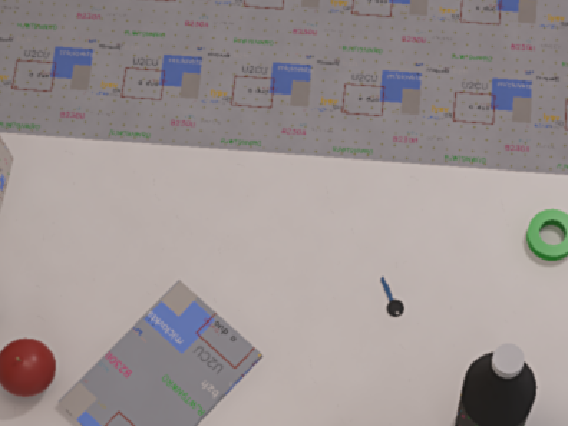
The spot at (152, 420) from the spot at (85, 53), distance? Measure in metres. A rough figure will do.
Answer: 1.2 m
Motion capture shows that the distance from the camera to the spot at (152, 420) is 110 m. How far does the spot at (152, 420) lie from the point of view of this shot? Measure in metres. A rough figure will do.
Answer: Roughly 1.7 m. The 110 m figure must have the wrong number or unit.
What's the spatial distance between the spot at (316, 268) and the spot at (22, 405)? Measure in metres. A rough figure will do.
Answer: 0.4 m
